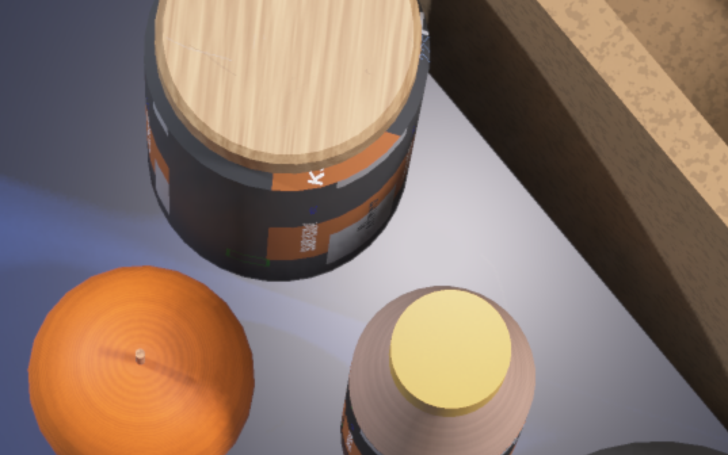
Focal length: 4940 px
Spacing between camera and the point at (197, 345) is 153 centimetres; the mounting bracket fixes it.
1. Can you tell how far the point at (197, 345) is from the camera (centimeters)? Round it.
153 centimetres
